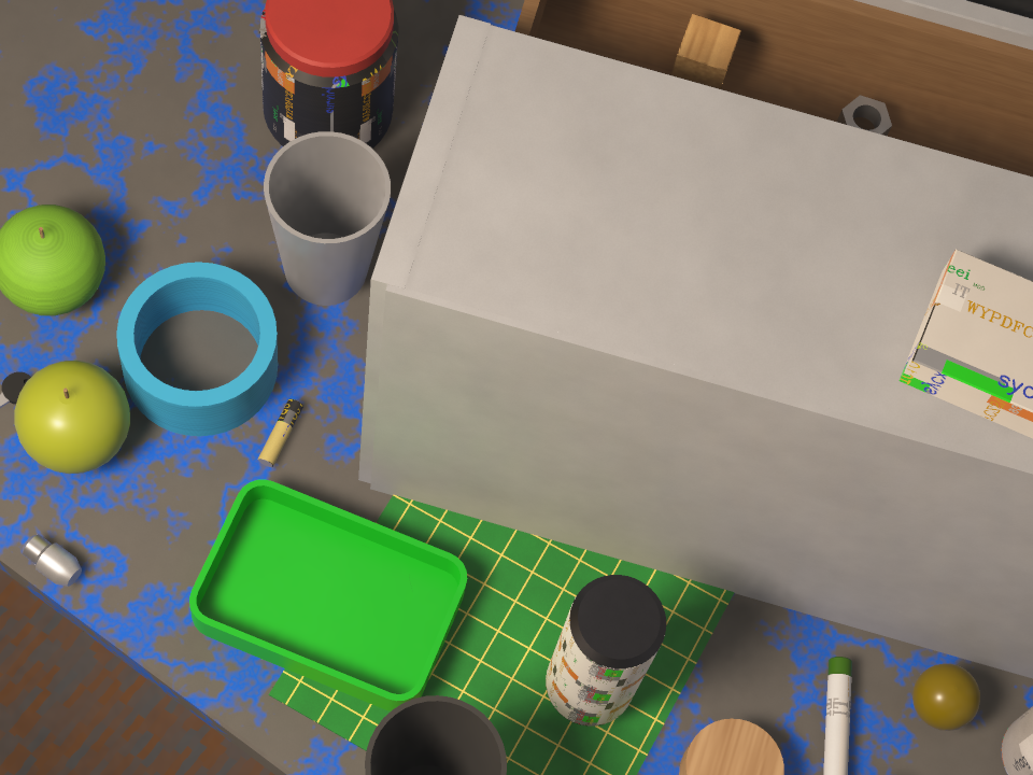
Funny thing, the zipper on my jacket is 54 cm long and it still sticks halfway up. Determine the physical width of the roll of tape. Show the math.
Distance from the camera ≈ 128.4 cm
Edges: (119, 355), (277, 343)
Apparent size = √((277 − 119)² + (355 − 343)²) = 158 px
Focal length ≈ 2120 px
Physical size = distance from the camera × apparent size / focal length = 128.4 × 158 / 2120 = 9.6 cm
